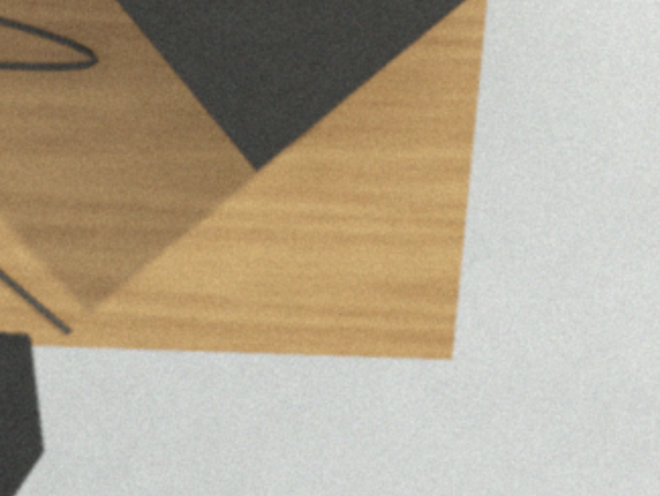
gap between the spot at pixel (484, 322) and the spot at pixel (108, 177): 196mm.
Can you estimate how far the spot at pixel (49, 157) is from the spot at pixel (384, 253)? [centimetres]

16.6 cm.

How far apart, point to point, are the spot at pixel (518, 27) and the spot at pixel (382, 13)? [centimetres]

12.1 cm.

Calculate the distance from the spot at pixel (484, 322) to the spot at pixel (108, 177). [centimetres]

19.6 cm.

